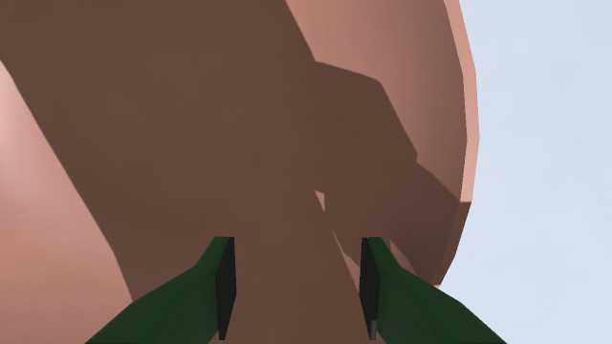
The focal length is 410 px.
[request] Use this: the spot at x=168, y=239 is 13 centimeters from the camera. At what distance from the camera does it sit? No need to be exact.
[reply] 13 centimeters
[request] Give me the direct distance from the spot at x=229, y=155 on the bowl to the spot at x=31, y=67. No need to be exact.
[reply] 6 centimeters
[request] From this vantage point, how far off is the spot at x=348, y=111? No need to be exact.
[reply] 11 centimeters
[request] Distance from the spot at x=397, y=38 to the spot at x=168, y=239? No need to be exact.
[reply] 9 centimeters
